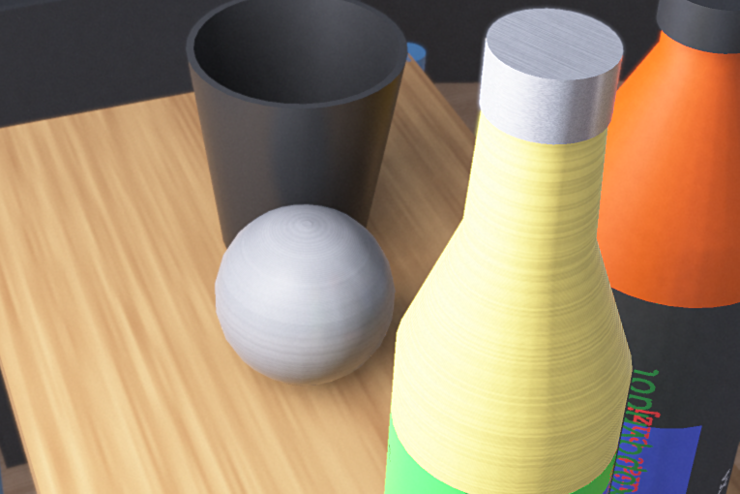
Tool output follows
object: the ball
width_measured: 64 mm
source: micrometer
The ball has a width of 64 mm.
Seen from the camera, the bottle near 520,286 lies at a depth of 356 mm.
